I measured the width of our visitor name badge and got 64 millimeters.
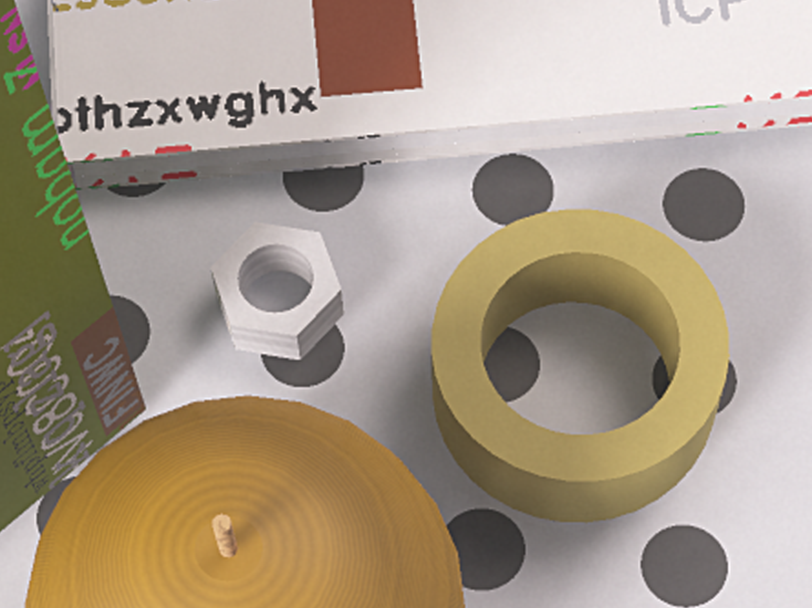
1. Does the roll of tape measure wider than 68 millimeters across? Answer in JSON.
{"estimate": false}
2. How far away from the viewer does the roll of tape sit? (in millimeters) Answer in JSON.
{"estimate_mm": 382}
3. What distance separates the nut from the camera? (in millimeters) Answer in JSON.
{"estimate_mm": 390}
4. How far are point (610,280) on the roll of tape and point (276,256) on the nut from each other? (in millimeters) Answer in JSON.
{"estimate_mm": 57}
